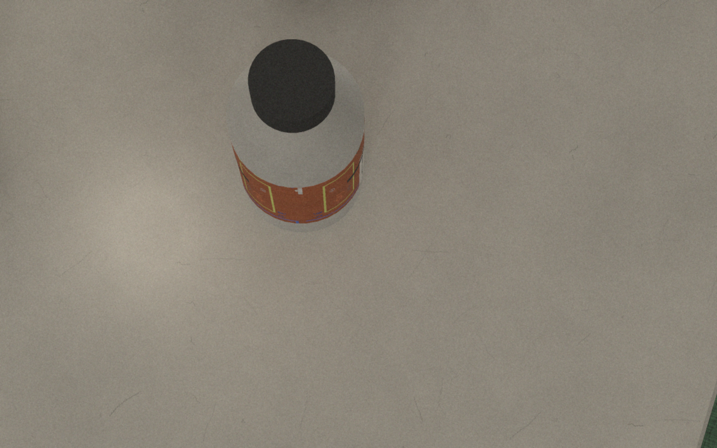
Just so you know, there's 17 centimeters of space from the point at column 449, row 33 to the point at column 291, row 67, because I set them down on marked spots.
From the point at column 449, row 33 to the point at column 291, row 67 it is 17 centimeters.
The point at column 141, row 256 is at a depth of 70 centimeters.
